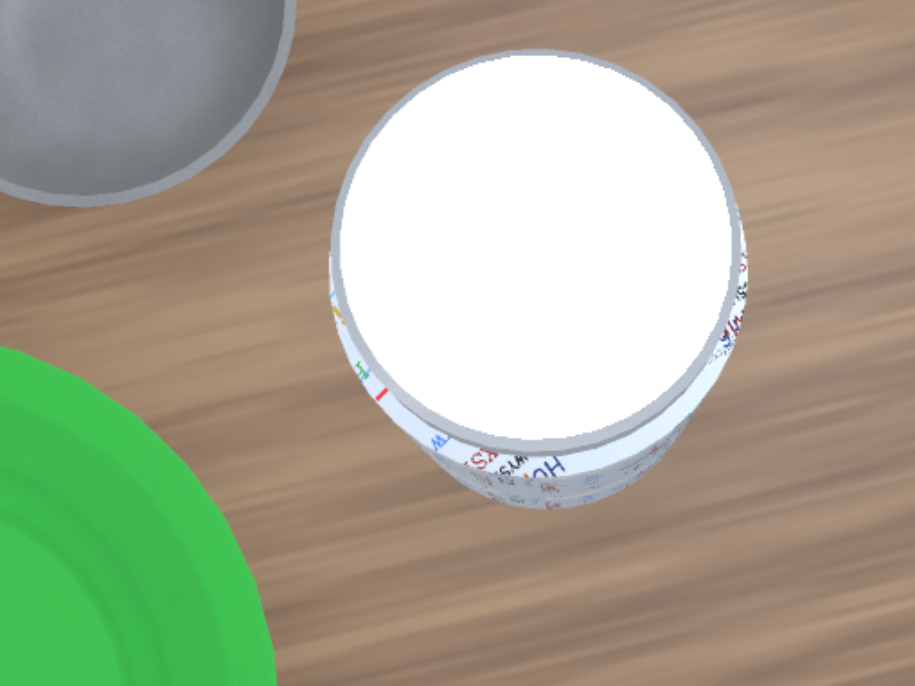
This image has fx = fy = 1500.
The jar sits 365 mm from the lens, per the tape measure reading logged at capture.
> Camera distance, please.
365 mm.
